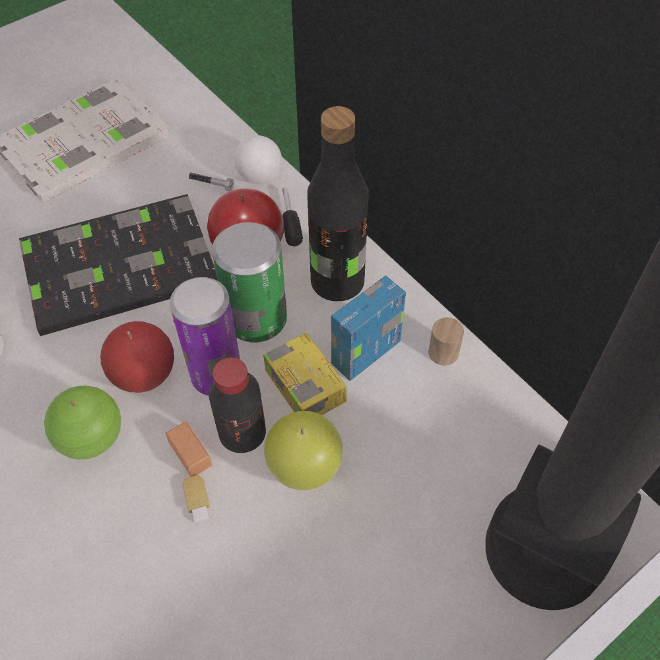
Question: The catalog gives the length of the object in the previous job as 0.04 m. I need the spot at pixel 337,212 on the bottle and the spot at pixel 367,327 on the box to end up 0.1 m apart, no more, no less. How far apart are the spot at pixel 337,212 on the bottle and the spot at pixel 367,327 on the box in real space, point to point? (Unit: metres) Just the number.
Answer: 0.11

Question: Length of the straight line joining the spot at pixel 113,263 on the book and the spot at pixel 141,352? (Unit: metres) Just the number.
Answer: 0.17

